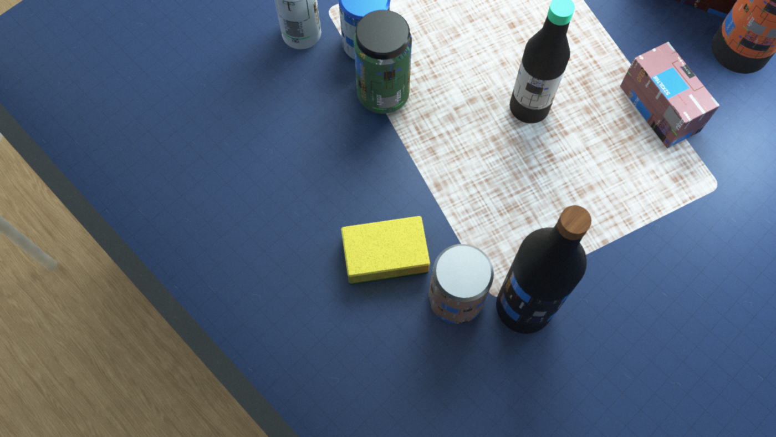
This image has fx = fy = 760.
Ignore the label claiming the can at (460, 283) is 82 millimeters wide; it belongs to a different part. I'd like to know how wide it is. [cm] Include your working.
Depth ≈ 91.6 cm
Endpoints: (432, 274), (487, 293)
Size in the image = √((487 − 432)² + (293 − 274)²) = 58 px
Physical size = depth × size in the image / focal length = 91.6 × 58 / 760 = 7.0 cm
